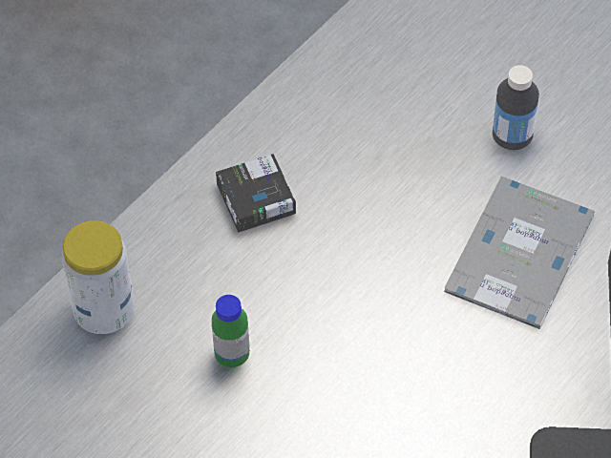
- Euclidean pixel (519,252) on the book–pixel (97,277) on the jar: 0.53 meters
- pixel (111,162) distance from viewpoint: 3.42 meters
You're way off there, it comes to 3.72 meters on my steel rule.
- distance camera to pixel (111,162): 3.72 meters
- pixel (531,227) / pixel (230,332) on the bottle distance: 0.46 meters
